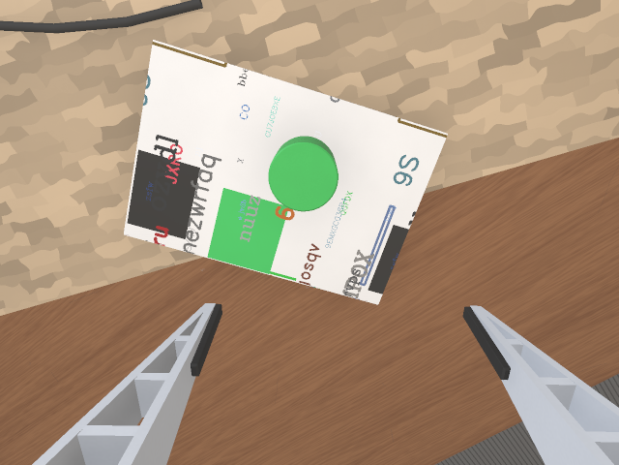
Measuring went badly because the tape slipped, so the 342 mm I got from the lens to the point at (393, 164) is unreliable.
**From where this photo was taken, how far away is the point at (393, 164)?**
roughly 261 mm

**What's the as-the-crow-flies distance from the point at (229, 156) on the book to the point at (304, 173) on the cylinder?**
roughly 59 mm

